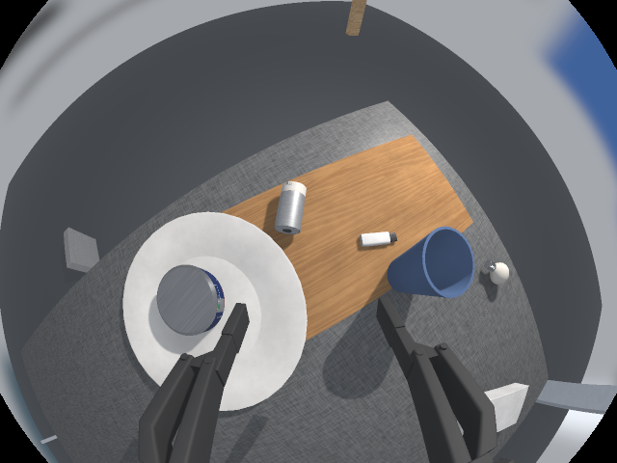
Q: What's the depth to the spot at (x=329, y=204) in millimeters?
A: approx. 301 mm
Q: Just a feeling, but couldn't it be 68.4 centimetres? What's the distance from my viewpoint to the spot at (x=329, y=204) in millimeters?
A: approx. 301 mm
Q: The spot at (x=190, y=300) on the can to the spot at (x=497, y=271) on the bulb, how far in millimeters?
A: approx. 450 mm
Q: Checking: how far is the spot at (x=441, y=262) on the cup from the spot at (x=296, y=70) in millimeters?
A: approx. 2138 mm
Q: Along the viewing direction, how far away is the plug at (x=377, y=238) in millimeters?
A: approx. 281 mm
